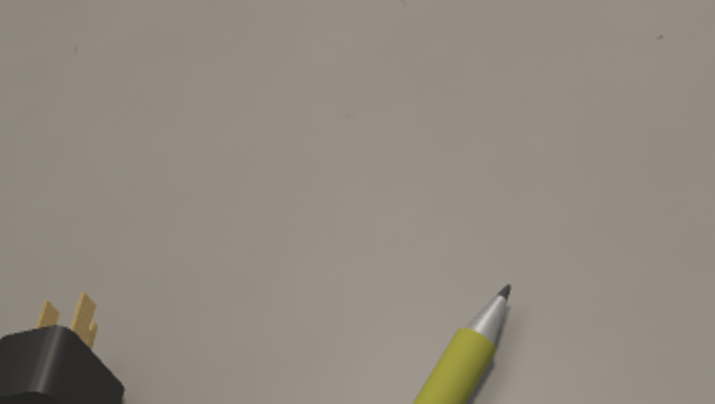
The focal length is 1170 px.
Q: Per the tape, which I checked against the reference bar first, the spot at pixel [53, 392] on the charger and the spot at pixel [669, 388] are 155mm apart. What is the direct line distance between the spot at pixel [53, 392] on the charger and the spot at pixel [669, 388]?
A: 155mm
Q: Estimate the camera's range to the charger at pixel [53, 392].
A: 304mm
